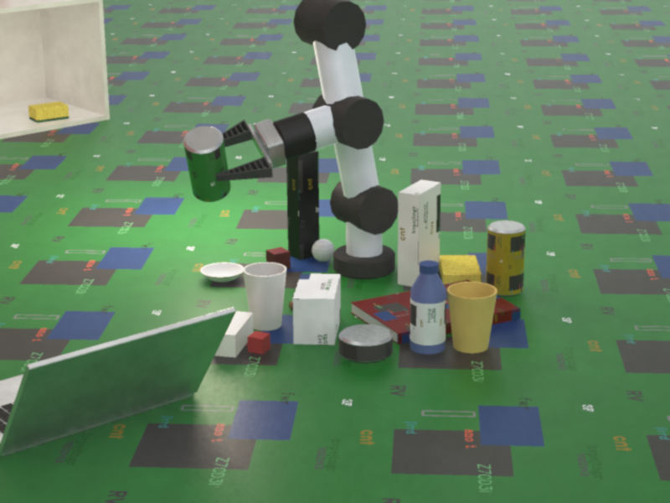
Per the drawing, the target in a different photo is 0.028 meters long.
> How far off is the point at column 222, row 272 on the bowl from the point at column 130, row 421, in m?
0.63
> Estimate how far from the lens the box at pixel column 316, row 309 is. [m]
2.23
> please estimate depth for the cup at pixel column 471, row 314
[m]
2.18
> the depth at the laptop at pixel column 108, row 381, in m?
1.88
